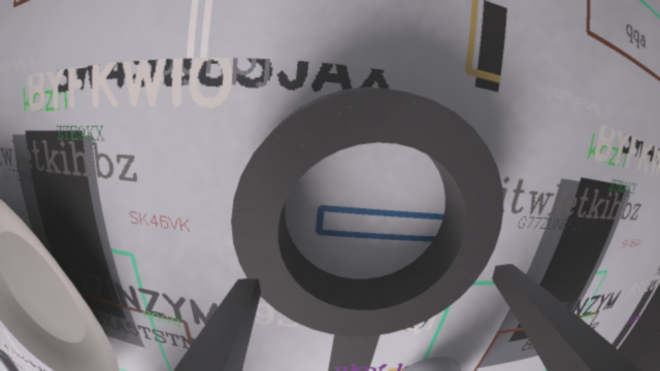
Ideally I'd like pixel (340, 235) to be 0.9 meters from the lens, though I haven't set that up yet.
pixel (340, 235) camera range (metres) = 0.142
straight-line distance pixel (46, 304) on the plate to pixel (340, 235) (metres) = 0.253
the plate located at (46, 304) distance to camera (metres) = 0.16
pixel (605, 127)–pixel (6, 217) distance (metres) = 0.393
